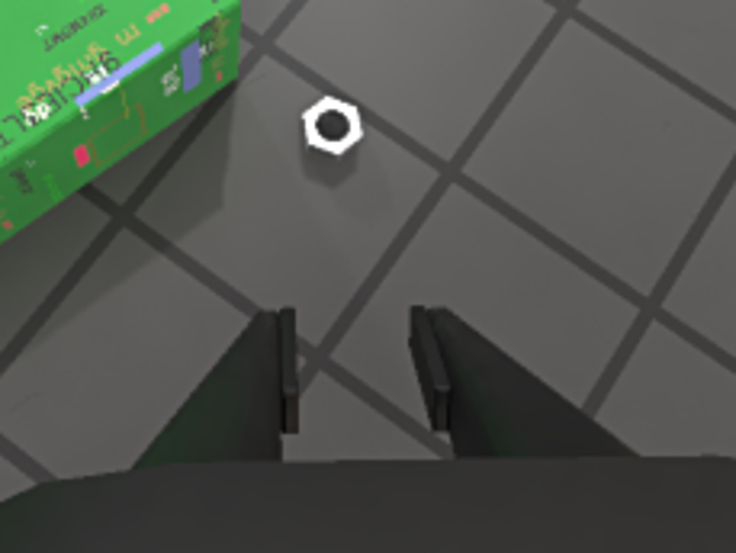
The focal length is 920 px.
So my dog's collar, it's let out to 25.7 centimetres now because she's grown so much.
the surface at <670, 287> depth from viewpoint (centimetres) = 22.8
